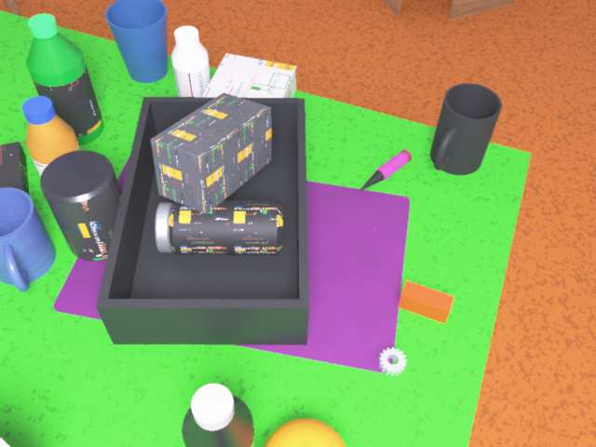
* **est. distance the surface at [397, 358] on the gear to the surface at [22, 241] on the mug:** 40.2 cm
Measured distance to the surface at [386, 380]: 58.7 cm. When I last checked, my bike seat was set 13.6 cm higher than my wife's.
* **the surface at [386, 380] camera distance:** 58.7 cm
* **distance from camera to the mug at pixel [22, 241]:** 60.4 cm
